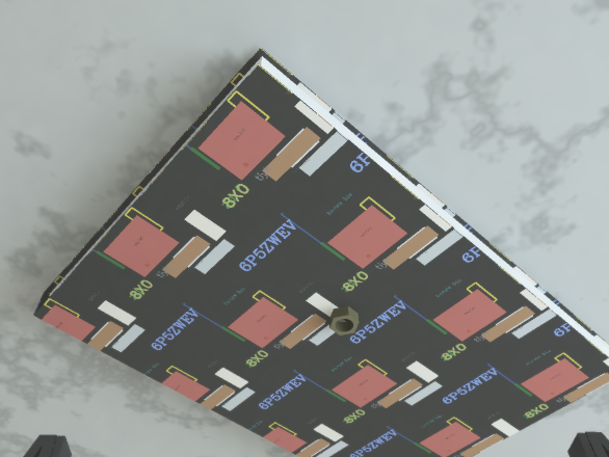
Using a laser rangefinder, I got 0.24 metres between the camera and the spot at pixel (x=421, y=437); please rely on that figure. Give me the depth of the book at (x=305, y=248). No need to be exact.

0.19 metres

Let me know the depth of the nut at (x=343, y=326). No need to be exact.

0.2 metres

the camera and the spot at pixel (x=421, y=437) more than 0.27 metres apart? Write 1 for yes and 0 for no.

0

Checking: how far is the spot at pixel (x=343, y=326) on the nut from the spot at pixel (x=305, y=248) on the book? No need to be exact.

0.03 metres

